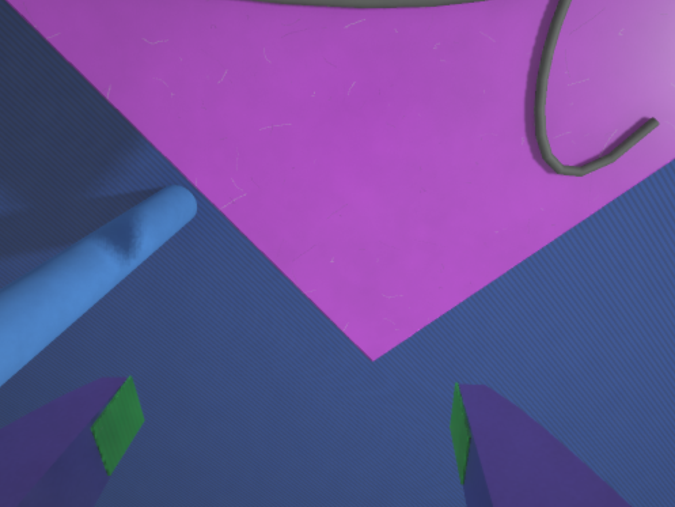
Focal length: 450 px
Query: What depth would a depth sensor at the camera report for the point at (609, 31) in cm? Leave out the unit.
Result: 25.8
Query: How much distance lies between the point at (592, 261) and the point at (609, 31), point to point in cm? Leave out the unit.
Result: 91.3
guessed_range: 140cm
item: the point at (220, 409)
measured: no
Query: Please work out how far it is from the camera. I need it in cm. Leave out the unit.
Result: 131
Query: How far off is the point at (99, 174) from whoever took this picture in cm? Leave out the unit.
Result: 105.6
